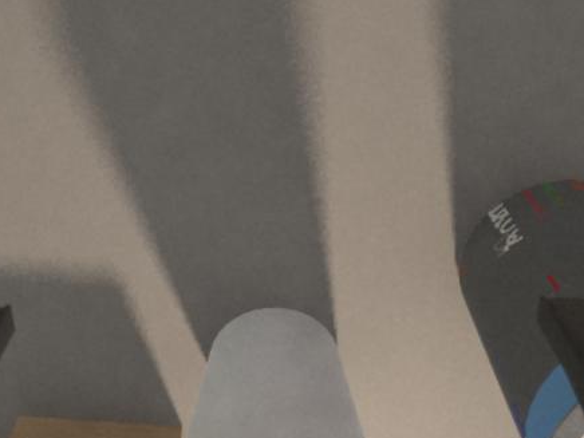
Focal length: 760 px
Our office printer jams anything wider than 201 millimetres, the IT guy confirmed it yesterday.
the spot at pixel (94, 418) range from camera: 338 millimetres
